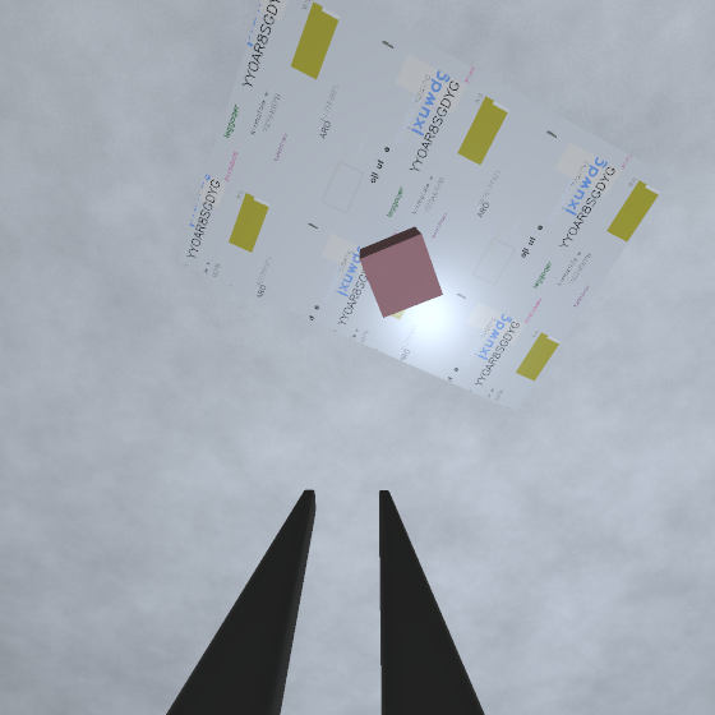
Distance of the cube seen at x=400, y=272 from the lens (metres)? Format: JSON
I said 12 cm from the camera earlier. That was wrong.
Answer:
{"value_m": 0.197}
